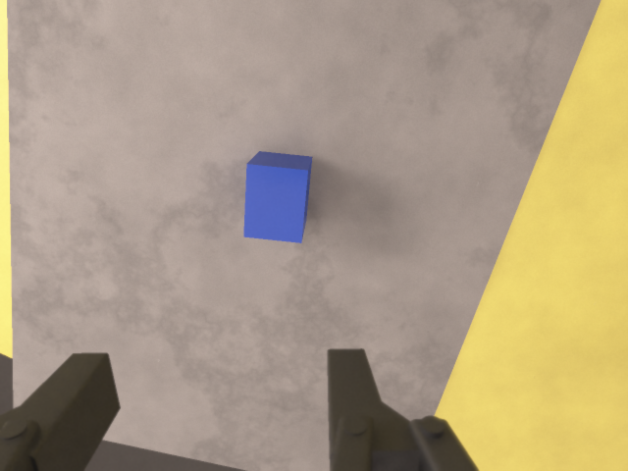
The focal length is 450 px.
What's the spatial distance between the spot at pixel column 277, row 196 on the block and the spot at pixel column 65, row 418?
I'd say 19 centimetres.

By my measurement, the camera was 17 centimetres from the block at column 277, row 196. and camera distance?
17 centimetres, as you mentioned.

